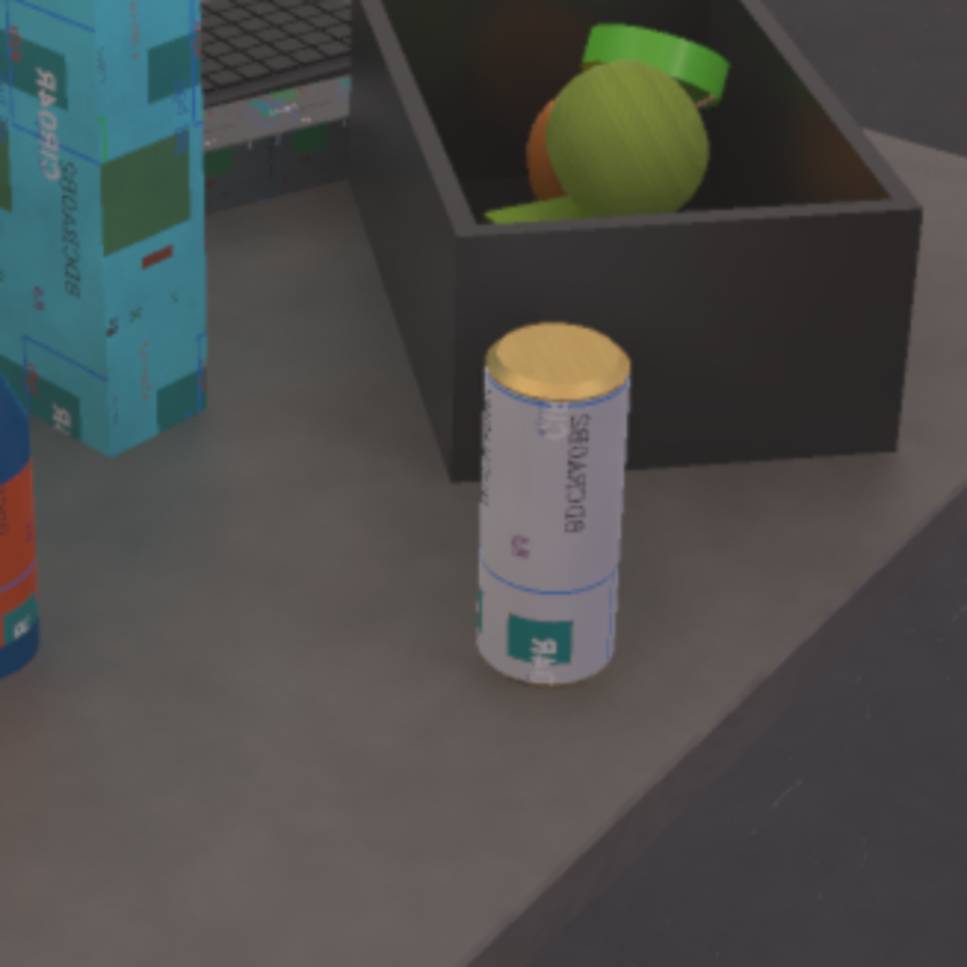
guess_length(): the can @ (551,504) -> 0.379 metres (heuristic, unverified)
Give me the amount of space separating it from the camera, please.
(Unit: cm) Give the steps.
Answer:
Actual size ≈ 14.0 cm
Opposite edges: (545, 687), (559, 327)
Apparent size = √((559 - 545)² + (687 - 327)²) = 360 px
Focal length ≈ 2600 px
Distance from the camera = focal length × actual size / apparent size = 2600 × 14.0 / 360 = 101.1 cm
